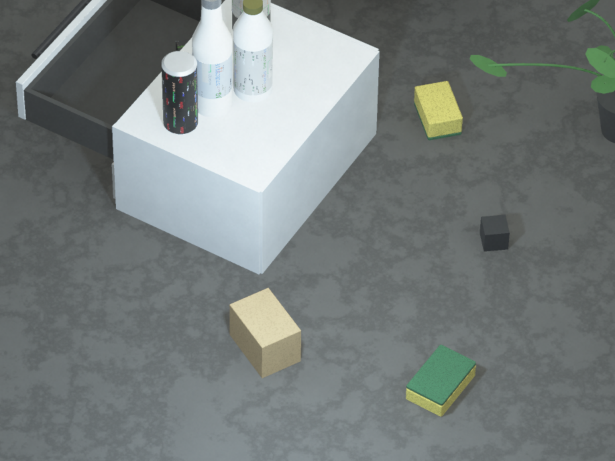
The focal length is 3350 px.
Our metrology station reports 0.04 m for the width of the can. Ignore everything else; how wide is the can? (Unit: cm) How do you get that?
True size ≈ 4.0 cm (from the question)
There's nothing to calculate: the width is 4.0 cm.
